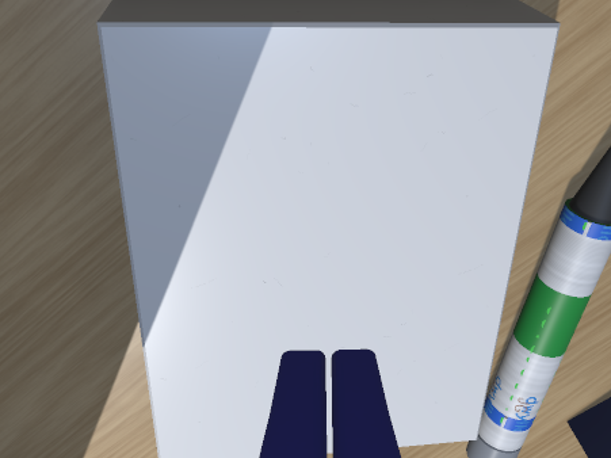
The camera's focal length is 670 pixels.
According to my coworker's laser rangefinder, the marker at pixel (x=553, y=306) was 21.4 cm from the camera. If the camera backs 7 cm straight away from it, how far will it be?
28.4 cm
